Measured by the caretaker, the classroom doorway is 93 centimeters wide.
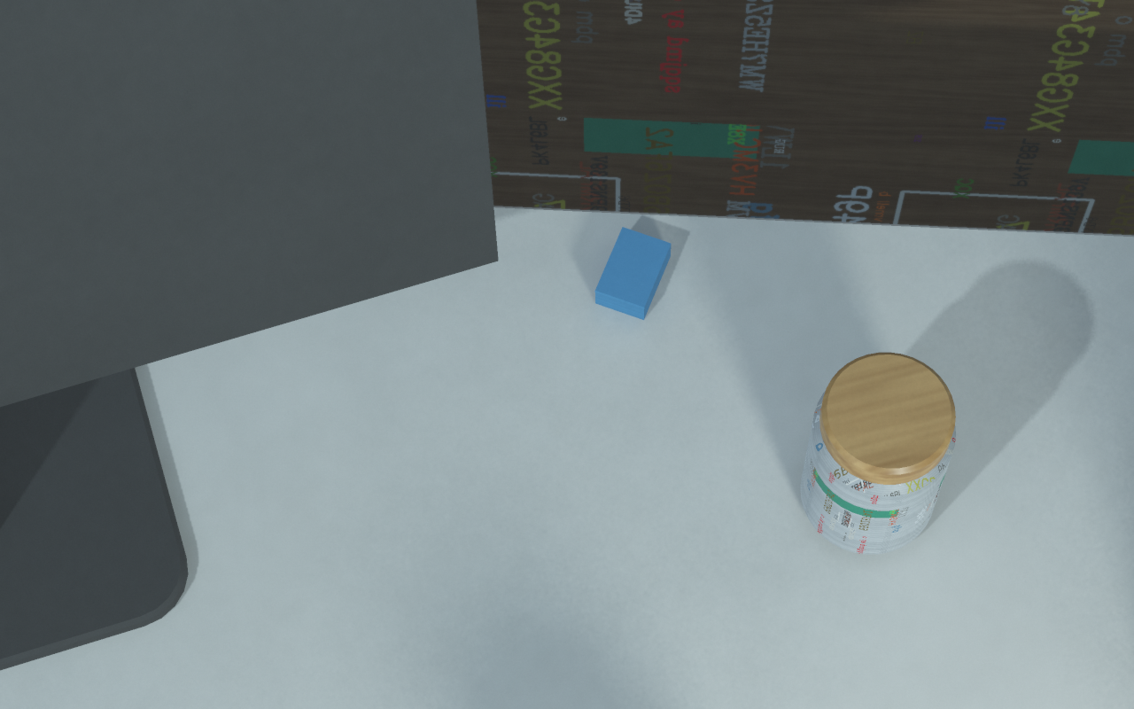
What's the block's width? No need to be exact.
3 centimeters.
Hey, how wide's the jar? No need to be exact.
6 centimeters.
